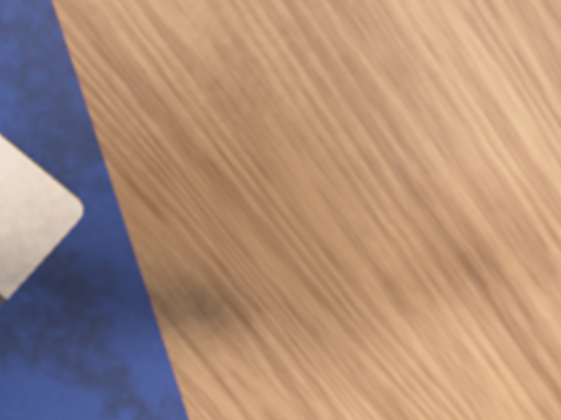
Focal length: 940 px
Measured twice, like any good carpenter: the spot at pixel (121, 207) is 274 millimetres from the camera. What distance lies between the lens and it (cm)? 27.4 cm
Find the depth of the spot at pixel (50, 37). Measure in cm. 25.8 cm
